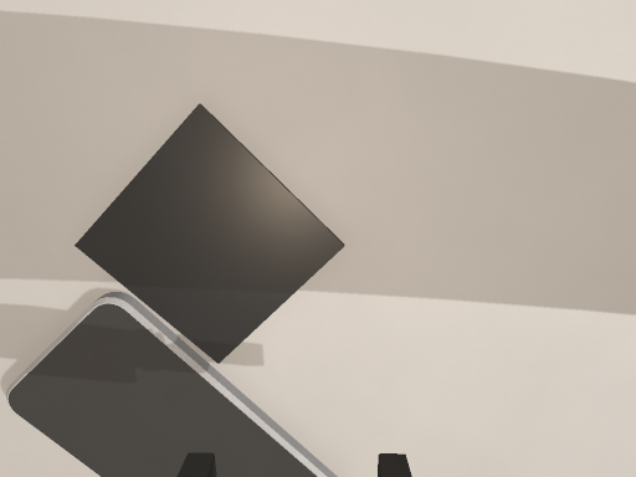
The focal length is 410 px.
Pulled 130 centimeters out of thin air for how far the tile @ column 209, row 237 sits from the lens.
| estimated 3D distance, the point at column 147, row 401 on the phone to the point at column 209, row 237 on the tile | 7.2 centimeters. |
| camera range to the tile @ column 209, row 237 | 15.2 centimeters. |
